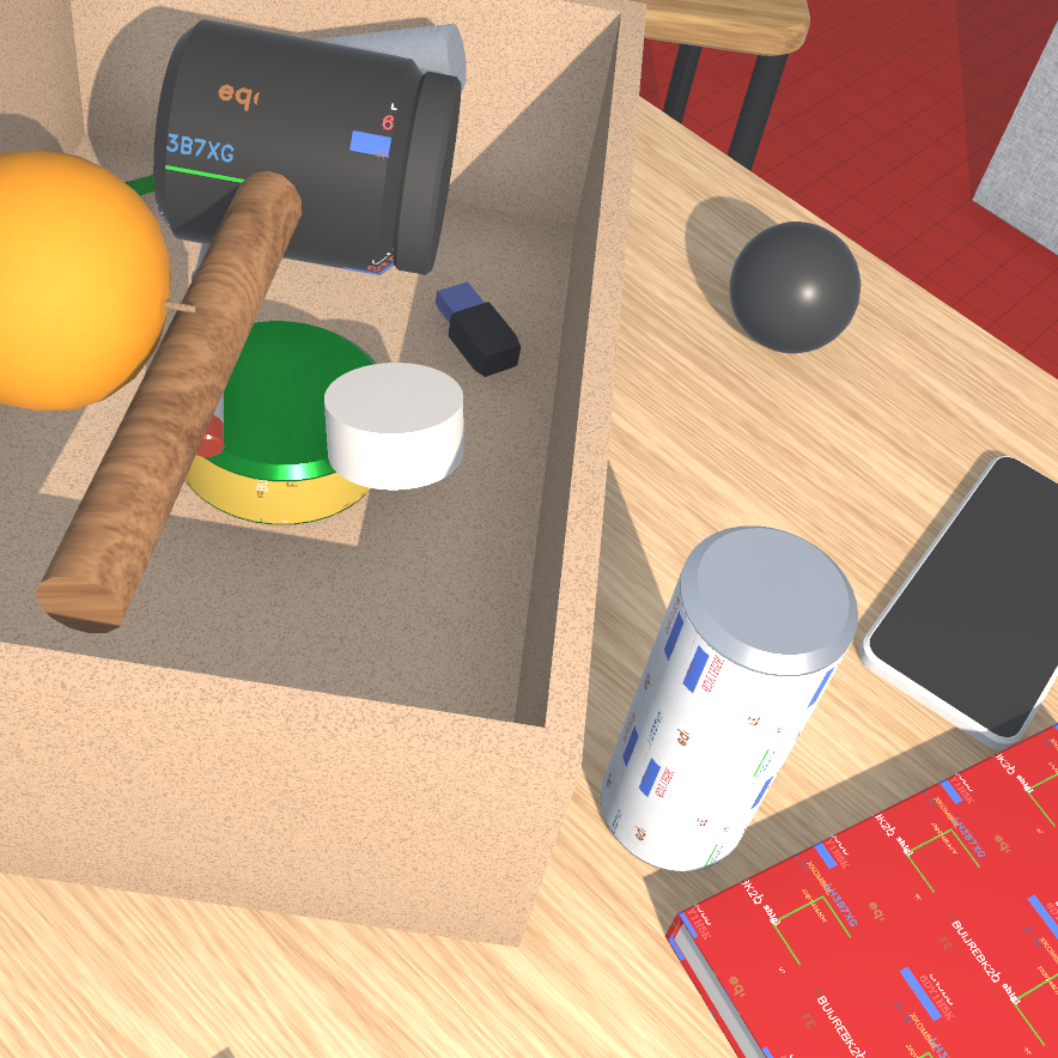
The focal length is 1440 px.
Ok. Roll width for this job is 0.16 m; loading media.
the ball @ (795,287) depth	0.634 m.
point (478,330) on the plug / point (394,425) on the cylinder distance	0.129 m.
